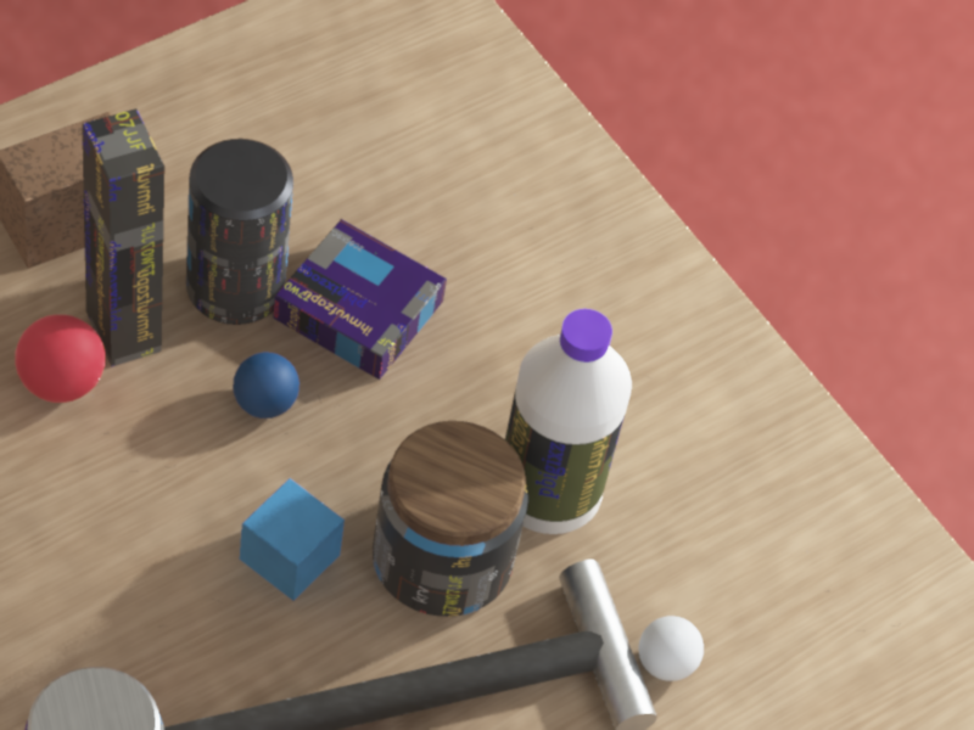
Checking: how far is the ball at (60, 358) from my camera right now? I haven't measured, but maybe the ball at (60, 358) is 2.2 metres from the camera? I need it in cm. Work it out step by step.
Real span ≈ 5.5 cm
Opposite edges: (28, 327), (90, 389)
Apparent span = √((90 - 28)² + (389 - 327)²) = 88 px
Focal length ≈ 2720 px
Depth = focal length × real span / apparent span = 2720 × 5.5 / 88 = 170.0 cm
